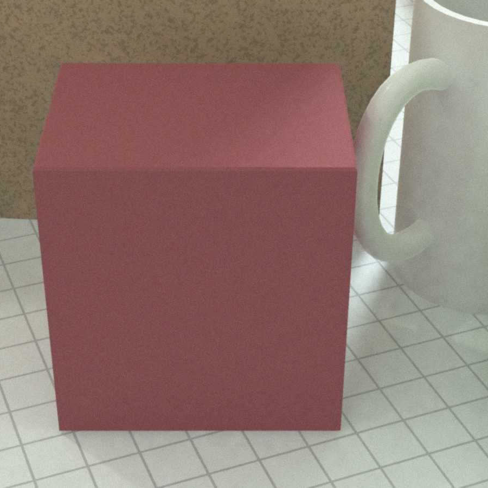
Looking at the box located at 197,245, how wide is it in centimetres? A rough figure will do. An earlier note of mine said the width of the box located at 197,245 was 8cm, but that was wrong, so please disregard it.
My estimate is 9cm.
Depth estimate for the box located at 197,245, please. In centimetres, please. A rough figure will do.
35cm, roughly.
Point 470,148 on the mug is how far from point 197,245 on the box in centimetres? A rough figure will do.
Estimated: 11cm.
